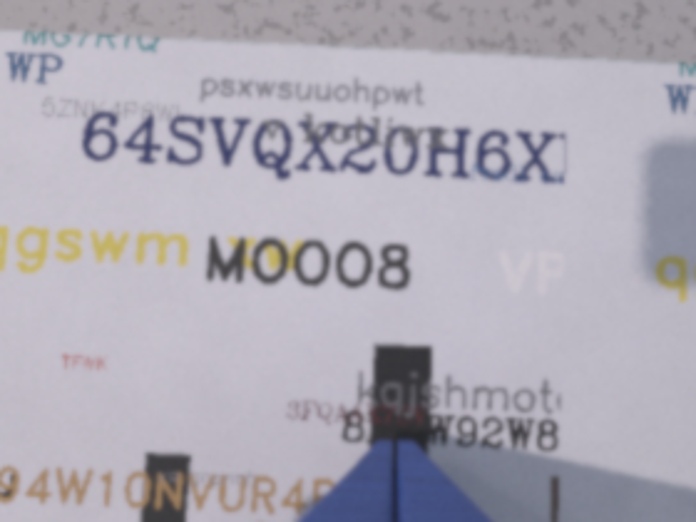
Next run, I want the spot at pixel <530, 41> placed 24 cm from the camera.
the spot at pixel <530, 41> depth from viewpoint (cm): 18.5
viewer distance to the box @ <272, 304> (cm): 13.1
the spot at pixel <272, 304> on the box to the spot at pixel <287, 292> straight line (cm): 0.4
